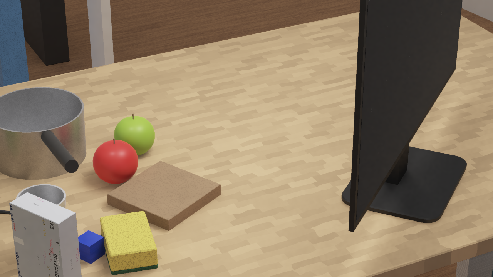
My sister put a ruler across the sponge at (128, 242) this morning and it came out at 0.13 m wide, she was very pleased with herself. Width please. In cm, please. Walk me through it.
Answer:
Real span ≈ 13.0 cm (as stated)
No estimate is needed, so the answer is 13.0 cm.
